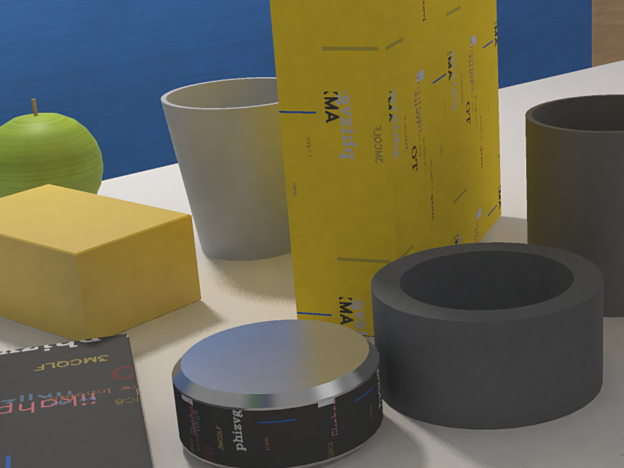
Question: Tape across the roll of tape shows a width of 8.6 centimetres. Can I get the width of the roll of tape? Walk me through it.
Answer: Real size ≈ 8.6 cm (given)
No estimate is needed, so the answer is 8.6 cm.
